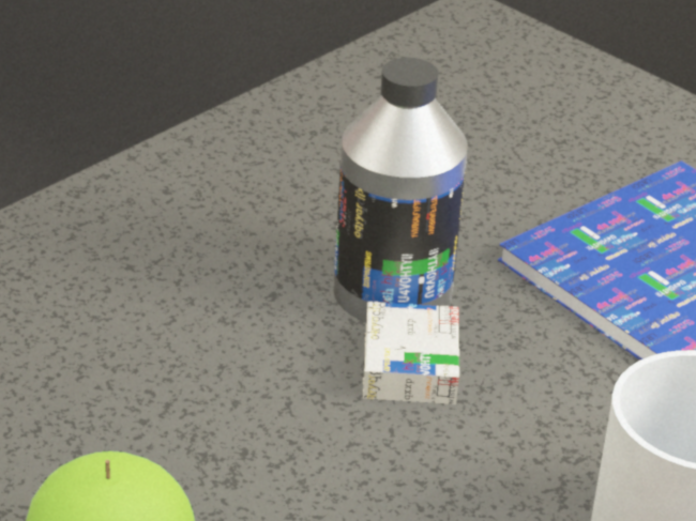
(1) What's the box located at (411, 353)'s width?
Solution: ~49 mm
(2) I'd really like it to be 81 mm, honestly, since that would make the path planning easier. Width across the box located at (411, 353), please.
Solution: ~49 mm
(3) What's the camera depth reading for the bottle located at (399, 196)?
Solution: ~1042 mm
